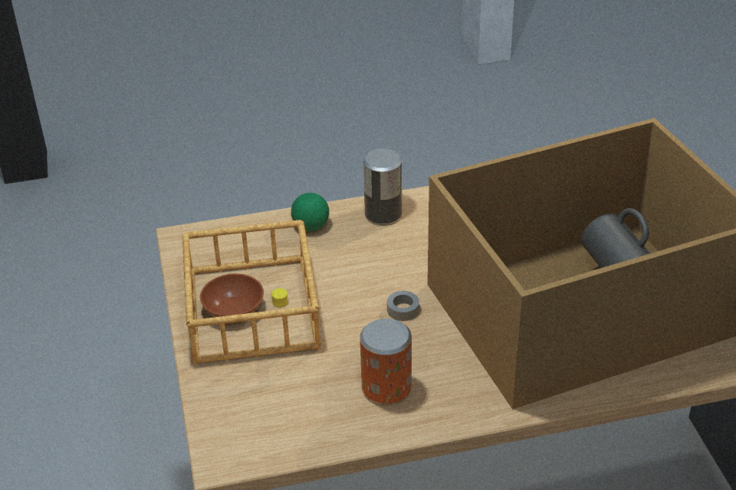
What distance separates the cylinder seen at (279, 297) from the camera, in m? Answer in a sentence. Along the camera's viewing axis, the cylinder seen at (279, 297) is 1.86 meters out.
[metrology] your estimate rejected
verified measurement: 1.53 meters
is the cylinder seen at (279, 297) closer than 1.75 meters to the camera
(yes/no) yes
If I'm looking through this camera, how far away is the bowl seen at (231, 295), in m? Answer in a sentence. The bowl seen at (231, 295) is at a depth of 1.55 meters.
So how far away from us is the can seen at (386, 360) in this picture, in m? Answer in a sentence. The can seen at (386, 360) is at a depth of 1.35 meters.
